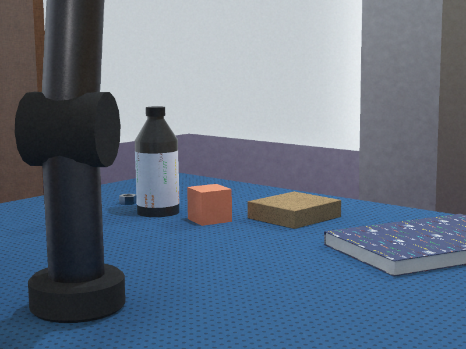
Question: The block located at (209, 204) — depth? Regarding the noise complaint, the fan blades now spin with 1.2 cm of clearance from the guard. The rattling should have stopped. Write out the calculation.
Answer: True size ≈ 6.7 cm
Opposite edges: (188, 205), (231, 204)
Size in pixels = √((231 - 188)² + (205 - 204)²) = 43 px
Focal length ≈ 780 px
Depth = focal length · true size / size in pixels = 780 · 6.7 / 43 = 121.5 cm
